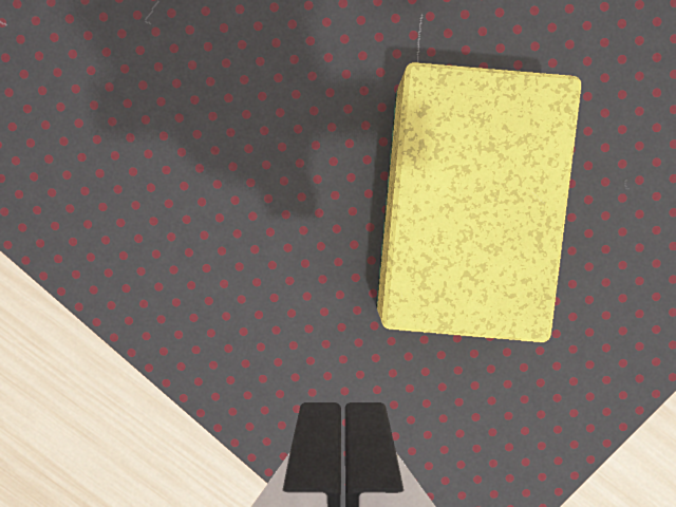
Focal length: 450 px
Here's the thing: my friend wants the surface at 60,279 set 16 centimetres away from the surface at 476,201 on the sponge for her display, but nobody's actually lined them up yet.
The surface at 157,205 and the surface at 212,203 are 3 centimetres apart.
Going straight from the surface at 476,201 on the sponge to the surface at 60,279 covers 20 centimetres.
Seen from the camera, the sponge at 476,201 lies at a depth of 18 centimetres.
